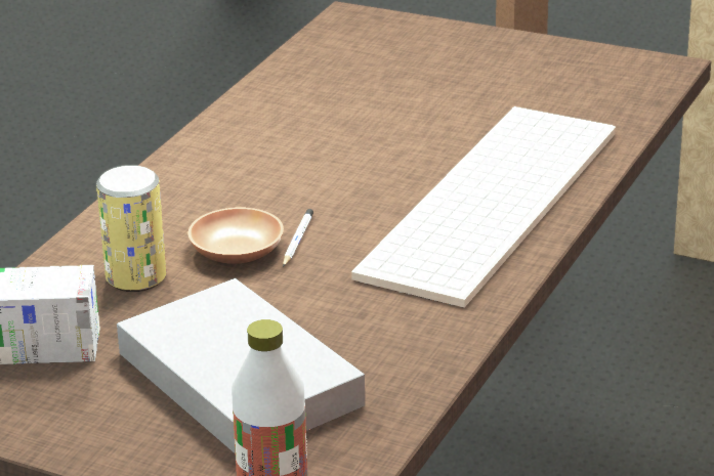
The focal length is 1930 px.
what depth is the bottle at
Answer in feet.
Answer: It's about 5.4 ft away.
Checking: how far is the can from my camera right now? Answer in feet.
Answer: Somewhere near 6.6 ft.
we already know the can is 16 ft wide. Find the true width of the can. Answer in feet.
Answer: Roughly 0.2 ft. The 16 ft figure must have the wrong number or unit.
